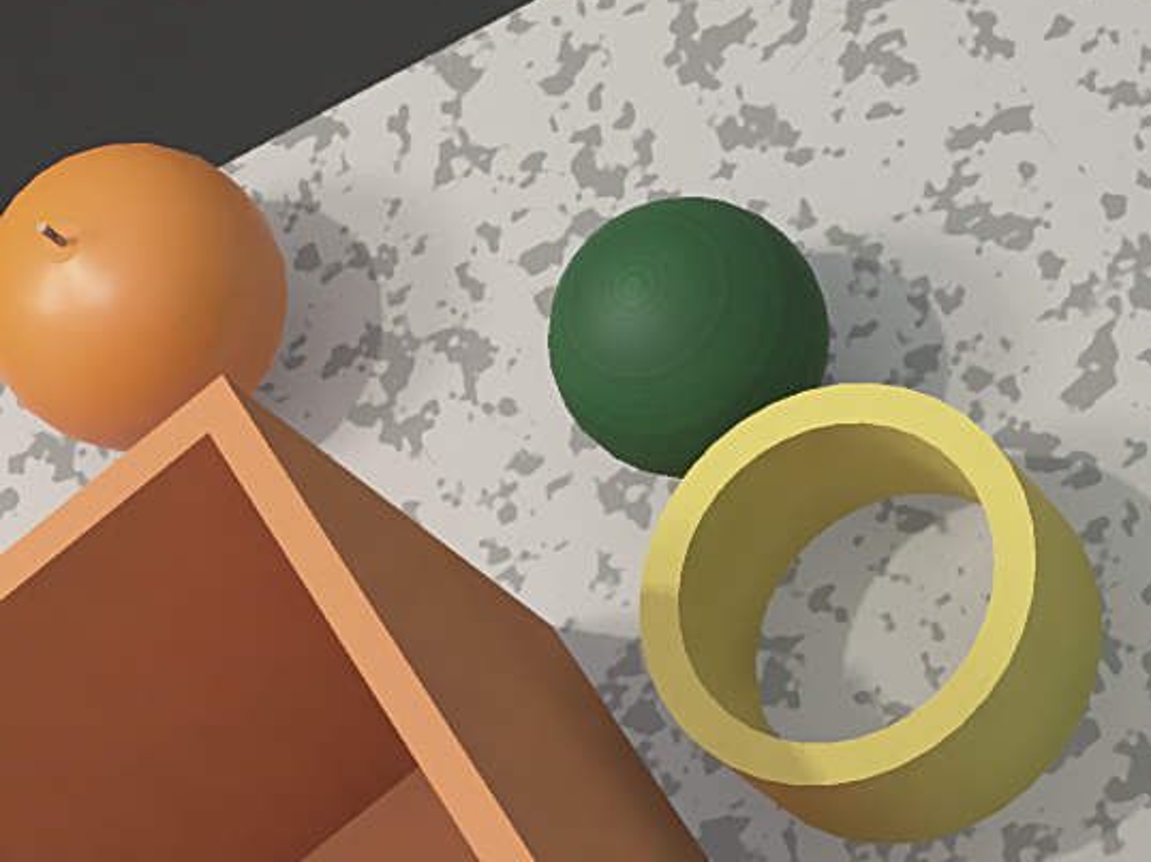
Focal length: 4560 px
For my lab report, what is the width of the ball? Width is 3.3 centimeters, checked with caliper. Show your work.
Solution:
Real size = 3.3 cm, as given
So the width is 3.3 cm.
